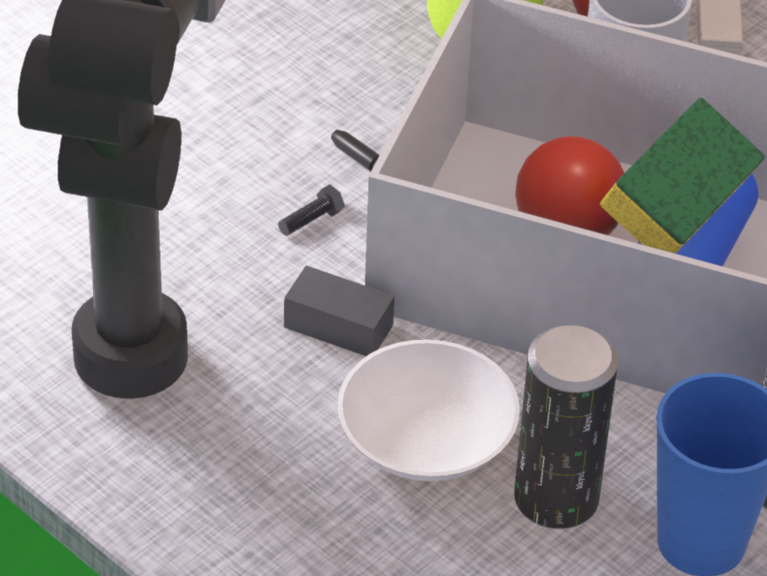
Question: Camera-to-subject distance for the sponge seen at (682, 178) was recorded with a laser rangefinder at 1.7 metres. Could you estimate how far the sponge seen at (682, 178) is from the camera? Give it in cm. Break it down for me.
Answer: Depth = 170.0 cm, as given
No estimate is needed, so the answer is 170.0 cm.
